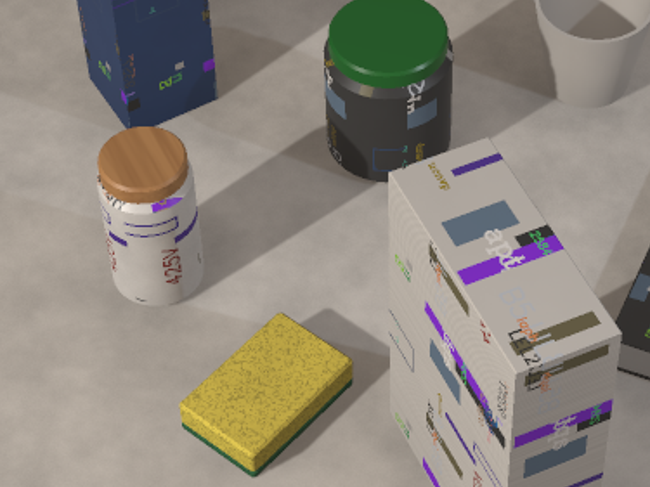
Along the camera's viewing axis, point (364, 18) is 145.7 centimeters out.
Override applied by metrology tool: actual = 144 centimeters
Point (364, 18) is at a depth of 144 centimeters.
